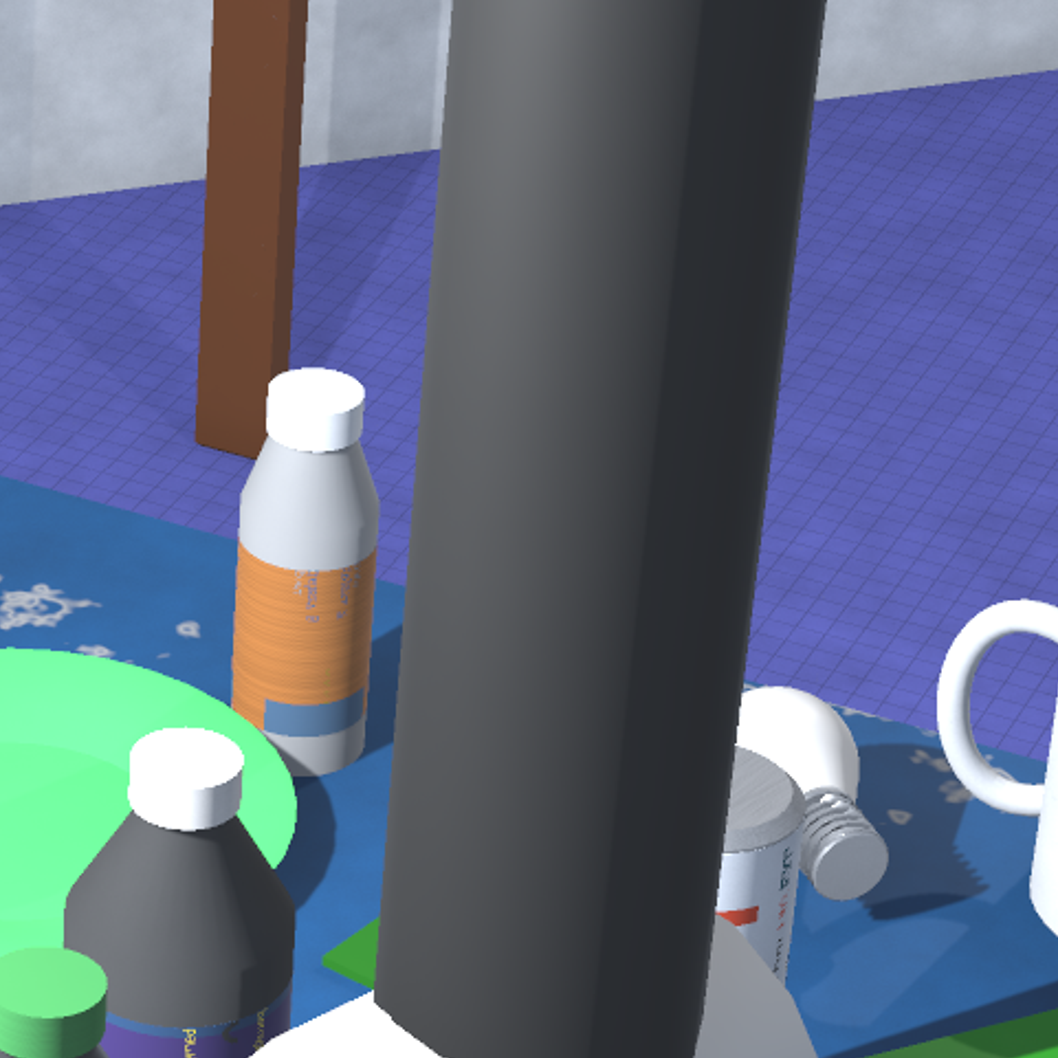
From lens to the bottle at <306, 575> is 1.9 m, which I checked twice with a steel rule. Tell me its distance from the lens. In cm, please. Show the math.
Distance = 190.0 cm (as stated)
So the depth is 190.0 cm.
